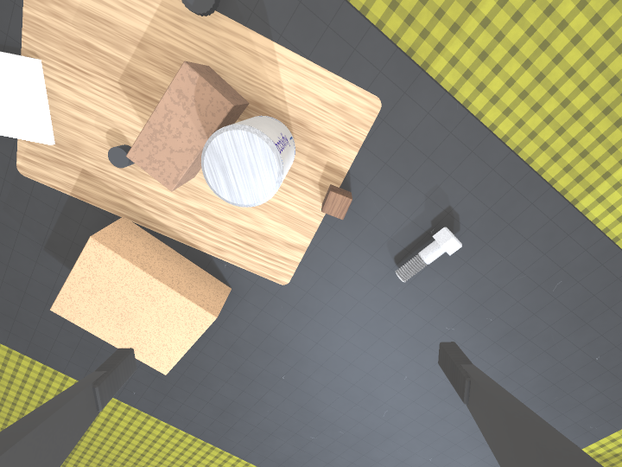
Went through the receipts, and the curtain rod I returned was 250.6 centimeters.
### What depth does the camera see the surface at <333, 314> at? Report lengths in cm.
47 centimeters

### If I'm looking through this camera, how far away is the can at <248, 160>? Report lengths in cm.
26.8 centimeters

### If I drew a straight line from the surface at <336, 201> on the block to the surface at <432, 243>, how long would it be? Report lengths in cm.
13.8 centimeters

